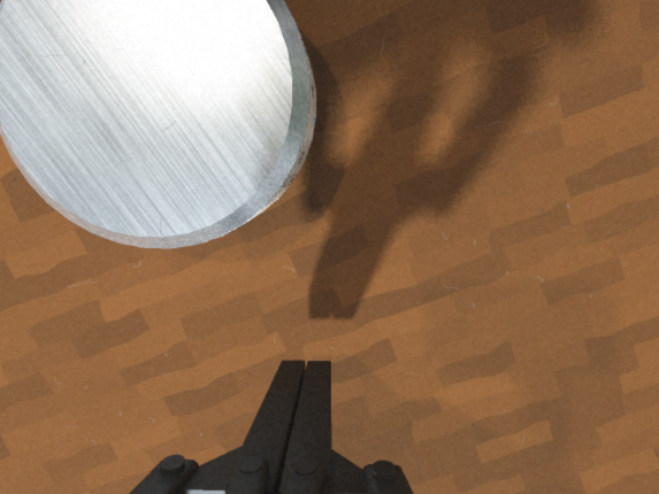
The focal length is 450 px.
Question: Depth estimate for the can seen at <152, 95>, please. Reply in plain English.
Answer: Measured from the camera, the can seen at <152, 95> is 0.116 meters away.

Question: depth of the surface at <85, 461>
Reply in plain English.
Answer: The depth of the surface at <85, 461> is 0.178 meters.

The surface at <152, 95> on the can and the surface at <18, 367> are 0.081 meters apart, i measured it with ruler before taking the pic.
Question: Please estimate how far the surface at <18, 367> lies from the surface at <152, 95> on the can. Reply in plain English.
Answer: The Euclidean distance from the surface at <152, 95> on the can to the surface at <18, 367> measures 0.081 meters.

